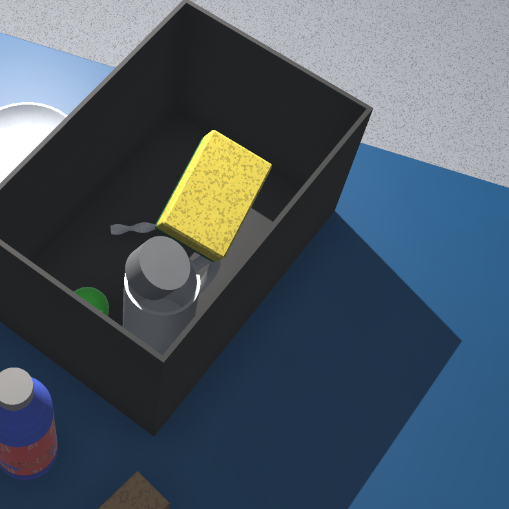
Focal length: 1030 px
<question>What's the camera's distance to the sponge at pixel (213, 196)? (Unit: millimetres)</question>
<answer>885 mm.</answer>
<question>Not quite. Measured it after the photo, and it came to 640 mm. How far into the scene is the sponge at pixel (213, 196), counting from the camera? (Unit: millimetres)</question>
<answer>The depth is 640 mm.</answer>
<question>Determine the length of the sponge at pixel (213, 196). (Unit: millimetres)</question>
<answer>It's 72 mm long.</answer>
